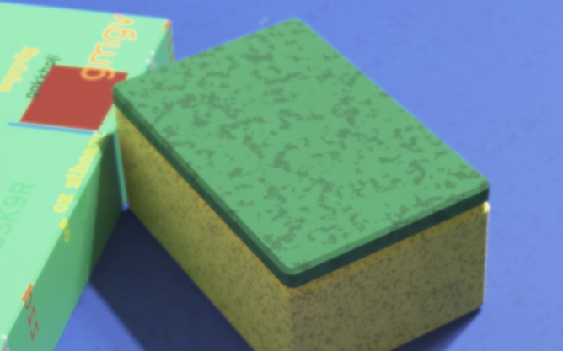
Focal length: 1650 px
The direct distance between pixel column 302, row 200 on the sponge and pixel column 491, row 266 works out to 64 mm.
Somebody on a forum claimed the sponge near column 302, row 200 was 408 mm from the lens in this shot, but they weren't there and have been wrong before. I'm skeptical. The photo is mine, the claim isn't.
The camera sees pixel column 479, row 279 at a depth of 393 mm.
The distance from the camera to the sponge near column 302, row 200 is 374 mm.
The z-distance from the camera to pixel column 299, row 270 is 357 mm.
